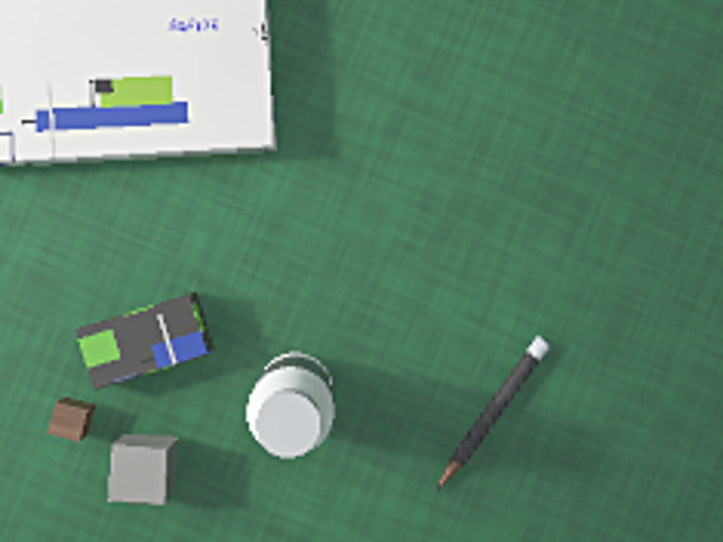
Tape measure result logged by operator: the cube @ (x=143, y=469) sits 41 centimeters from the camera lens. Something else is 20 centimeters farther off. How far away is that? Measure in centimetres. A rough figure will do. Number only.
61
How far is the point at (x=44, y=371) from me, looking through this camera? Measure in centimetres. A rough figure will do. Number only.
43
